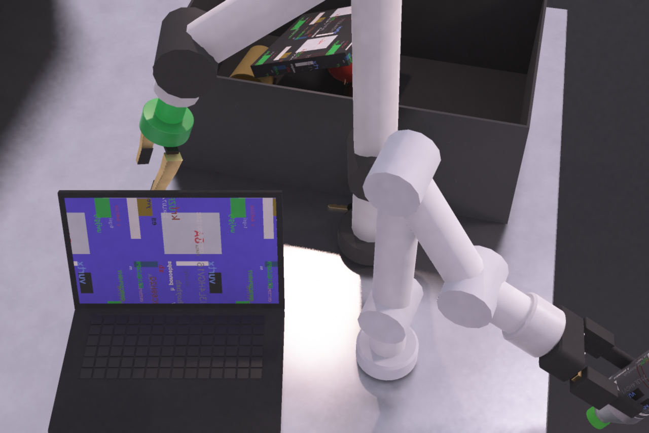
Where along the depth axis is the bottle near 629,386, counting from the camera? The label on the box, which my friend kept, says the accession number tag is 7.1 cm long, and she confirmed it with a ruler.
114.2 cm
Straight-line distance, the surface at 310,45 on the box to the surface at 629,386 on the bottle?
79.4 cm
